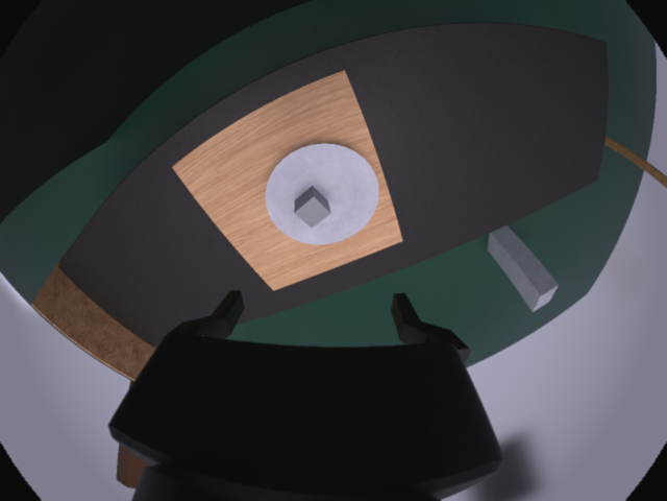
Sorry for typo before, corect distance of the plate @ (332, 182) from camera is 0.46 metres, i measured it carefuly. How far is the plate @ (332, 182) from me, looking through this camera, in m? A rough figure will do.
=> 0.46
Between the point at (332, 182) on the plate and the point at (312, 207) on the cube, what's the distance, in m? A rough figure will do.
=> 0.07
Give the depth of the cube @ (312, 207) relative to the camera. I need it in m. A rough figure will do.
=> 0.44
